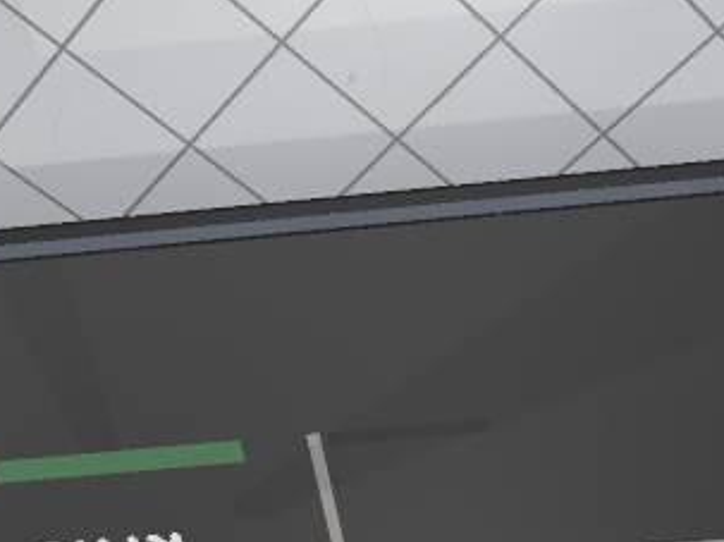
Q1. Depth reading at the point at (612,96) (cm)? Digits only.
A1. 11.3

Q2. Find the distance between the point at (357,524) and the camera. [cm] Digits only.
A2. 14.1

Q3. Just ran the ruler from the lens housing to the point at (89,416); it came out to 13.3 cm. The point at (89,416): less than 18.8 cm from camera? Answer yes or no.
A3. Yes

